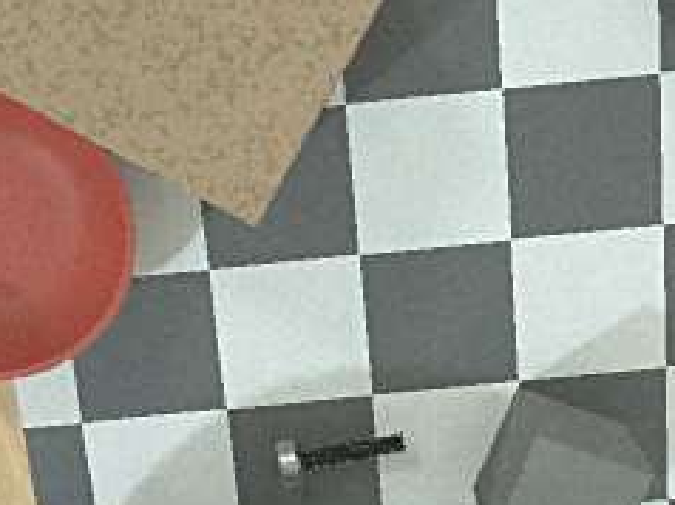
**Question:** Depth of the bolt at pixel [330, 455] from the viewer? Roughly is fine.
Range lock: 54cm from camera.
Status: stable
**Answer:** It's 54cm away.

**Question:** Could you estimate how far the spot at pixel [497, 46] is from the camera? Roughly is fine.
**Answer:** 51cm from the camera.

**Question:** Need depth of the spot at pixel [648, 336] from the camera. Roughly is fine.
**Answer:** The depth is 54cm.

